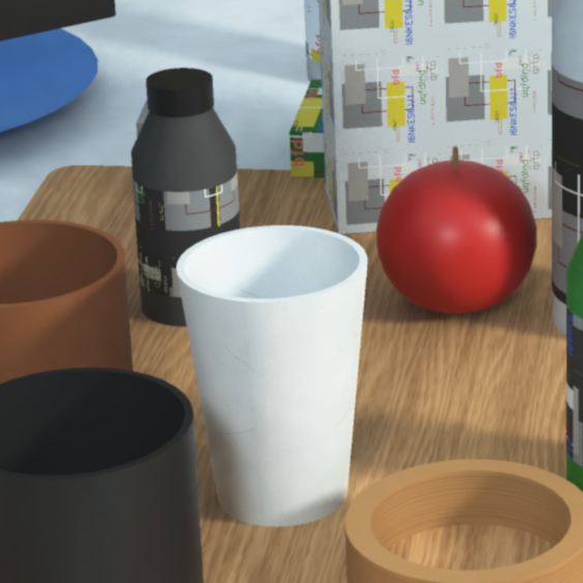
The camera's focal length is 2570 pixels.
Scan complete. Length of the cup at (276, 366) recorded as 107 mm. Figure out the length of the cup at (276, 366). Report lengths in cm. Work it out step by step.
Real span ≈ 10.7 cm (from the question)
So the length is 10.7 cm.
